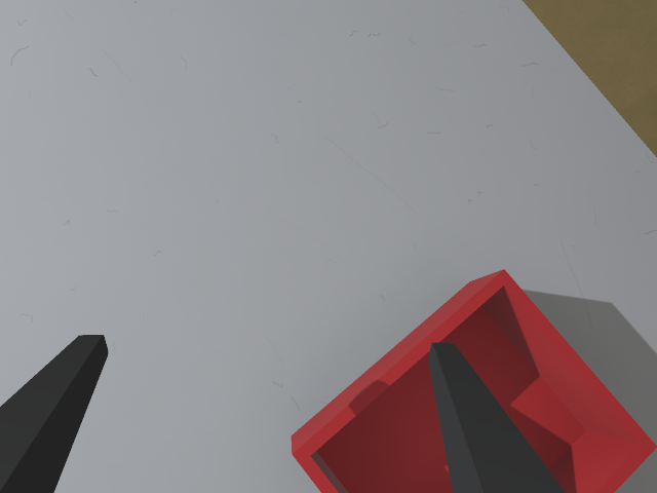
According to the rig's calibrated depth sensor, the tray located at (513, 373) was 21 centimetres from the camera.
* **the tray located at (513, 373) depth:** 21 centimetres
